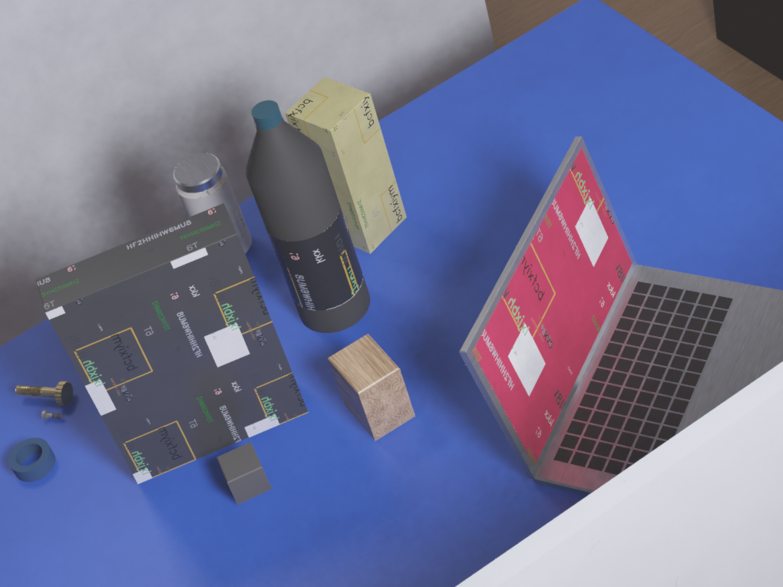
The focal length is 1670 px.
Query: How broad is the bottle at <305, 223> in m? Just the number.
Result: 0.09
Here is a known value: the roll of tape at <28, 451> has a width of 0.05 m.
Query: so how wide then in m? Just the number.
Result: 0.05
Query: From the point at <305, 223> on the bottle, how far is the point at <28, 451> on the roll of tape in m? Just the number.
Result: 0.44
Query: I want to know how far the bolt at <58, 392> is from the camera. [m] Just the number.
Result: 2.01
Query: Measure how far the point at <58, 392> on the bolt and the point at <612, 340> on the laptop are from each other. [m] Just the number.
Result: 0.67
